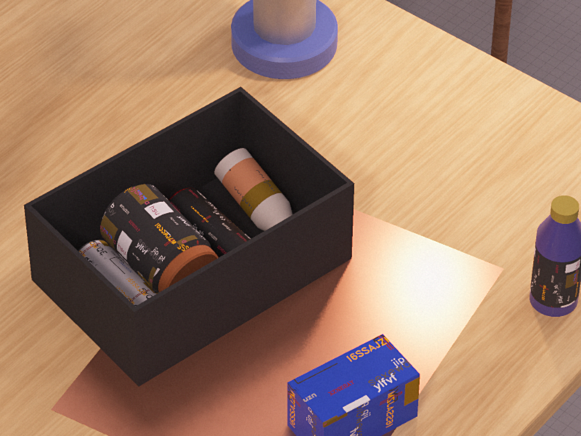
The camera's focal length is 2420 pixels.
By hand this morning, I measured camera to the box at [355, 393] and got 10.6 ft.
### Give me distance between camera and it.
10.6 ft

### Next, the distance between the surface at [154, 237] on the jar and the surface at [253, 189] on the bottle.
roughly 0.8 ft

